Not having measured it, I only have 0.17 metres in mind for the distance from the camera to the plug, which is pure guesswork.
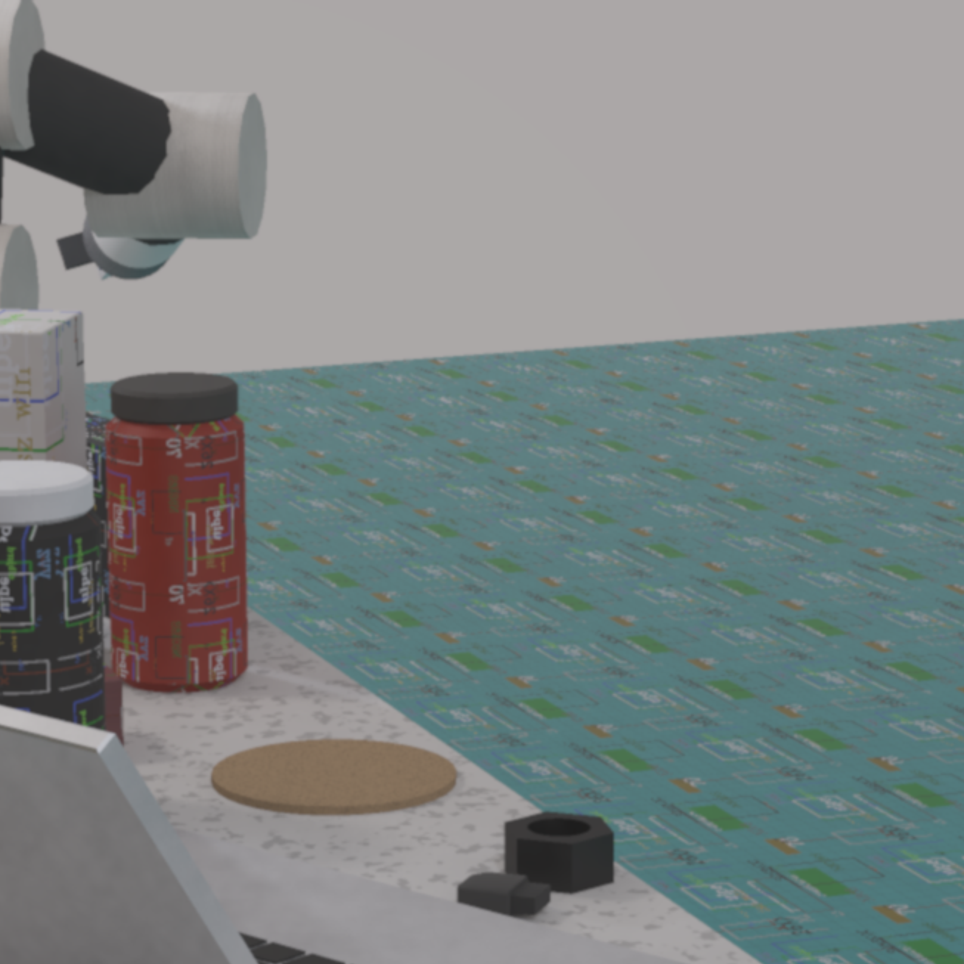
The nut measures 0.04 metres across.
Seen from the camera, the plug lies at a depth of 1.43 metres.
